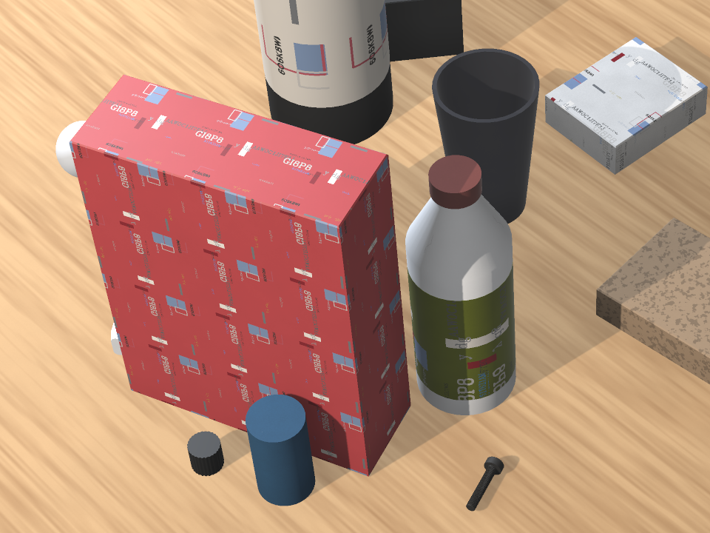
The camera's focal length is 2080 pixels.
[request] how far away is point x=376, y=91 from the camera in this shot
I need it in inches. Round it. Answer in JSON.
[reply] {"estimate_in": 56}
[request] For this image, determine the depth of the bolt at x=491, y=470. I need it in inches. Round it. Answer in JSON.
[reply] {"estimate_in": 49}
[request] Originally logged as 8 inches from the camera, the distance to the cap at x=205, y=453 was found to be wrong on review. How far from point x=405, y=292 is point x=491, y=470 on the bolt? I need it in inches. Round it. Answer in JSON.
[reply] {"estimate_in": 6}
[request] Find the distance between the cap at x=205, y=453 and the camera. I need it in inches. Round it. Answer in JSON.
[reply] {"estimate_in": 50}
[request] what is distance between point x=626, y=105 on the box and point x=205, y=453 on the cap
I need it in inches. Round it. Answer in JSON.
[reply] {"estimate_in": 15}
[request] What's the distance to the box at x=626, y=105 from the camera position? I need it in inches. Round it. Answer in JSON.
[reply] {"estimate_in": 56}
